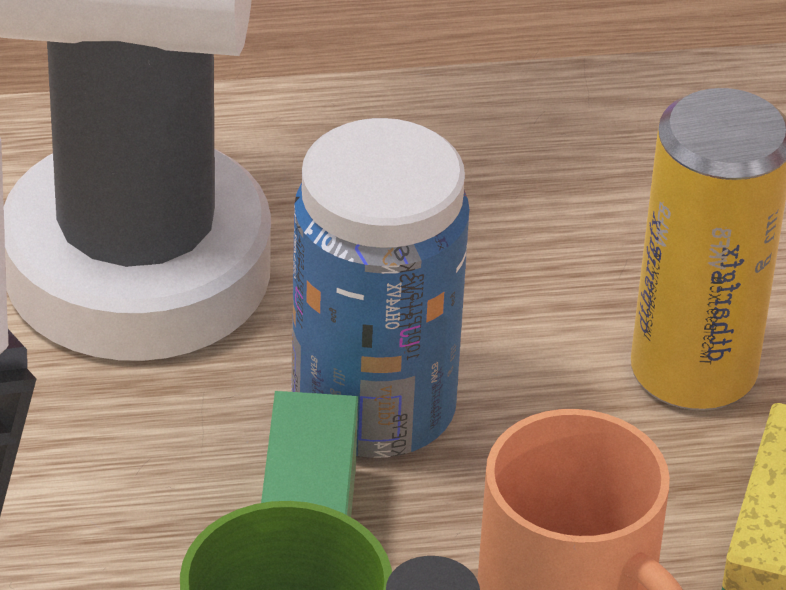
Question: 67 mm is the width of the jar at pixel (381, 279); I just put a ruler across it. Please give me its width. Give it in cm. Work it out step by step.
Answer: True size ~ 6.7 cm (given)
Answer: 6.7 cm
